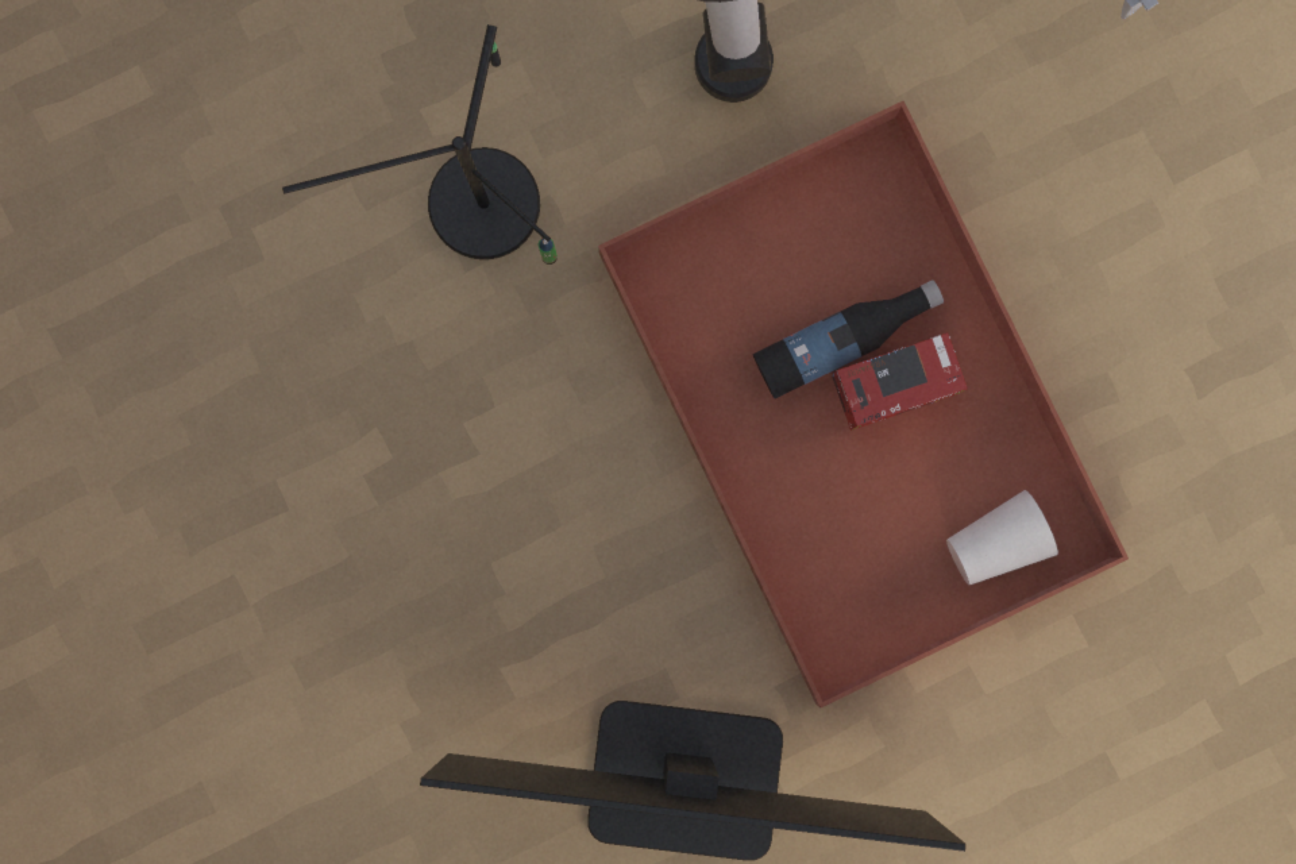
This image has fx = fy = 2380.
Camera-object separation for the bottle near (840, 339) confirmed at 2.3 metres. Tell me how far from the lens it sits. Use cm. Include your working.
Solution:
Depth = 230.0 cm (as stated)
There's nothing to calculate: the depth is 230.0 cm.
